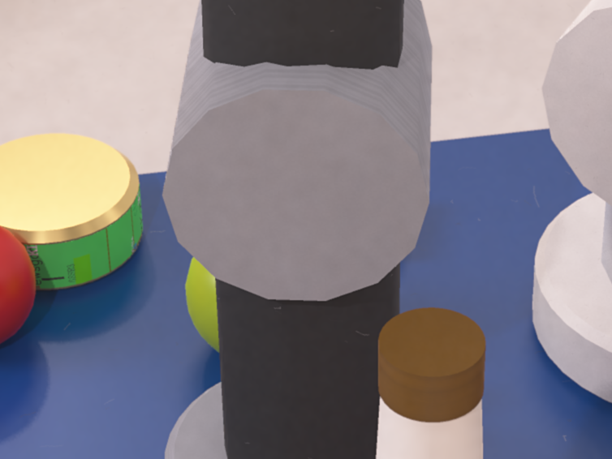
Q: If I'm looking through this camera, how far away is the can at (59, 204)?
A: 39.1 inches
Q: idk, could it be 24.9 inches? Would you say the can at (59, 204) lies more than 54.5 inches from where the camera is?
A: no
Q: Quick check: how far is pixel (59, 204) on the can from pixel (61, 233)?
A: 0.8 inches
